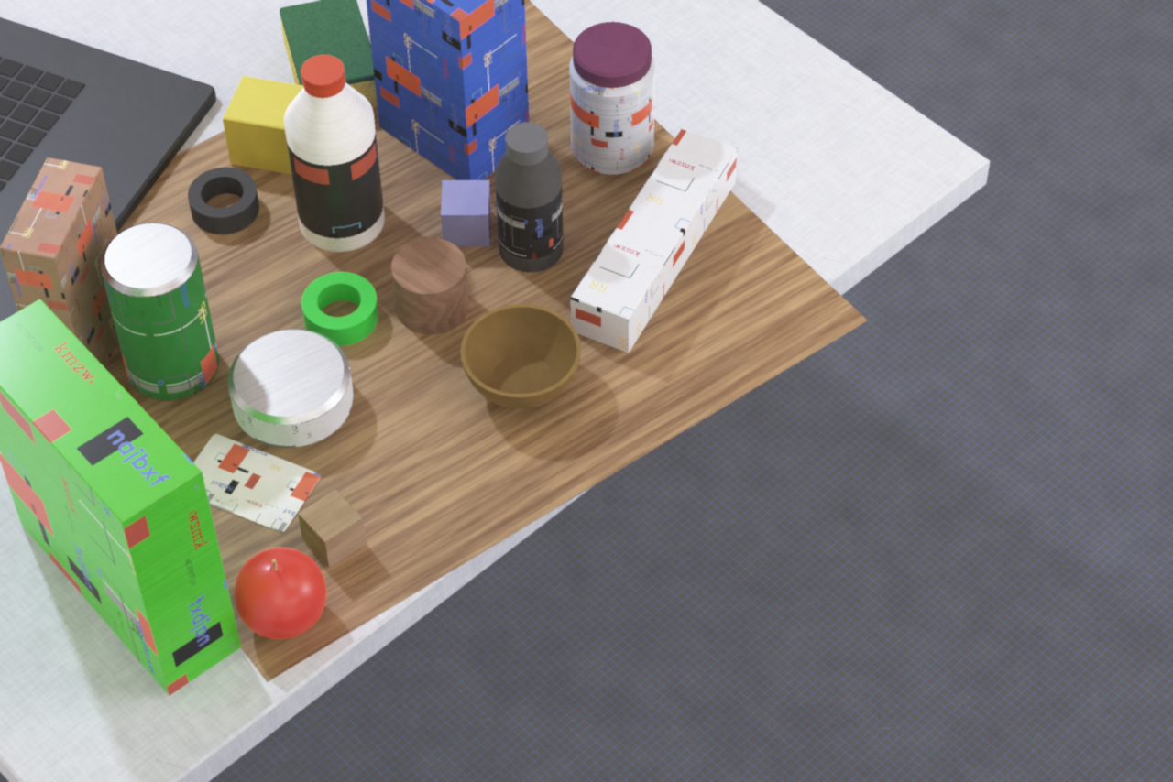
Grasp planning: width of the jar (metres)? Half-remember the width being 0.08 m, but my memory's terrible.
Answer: Probably around 0.06 m.
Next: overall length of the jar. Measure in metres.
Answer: I'd put the jar at 0.12 m.
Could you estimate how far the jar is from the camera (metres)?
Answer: 1.8 m, roughly.
